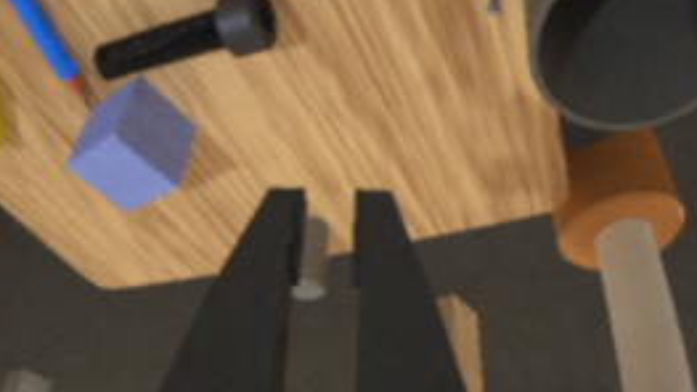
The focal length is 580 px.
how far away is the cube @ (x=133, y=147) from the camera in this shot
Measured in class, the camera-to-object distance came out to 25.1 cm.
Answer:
25.1 cm.
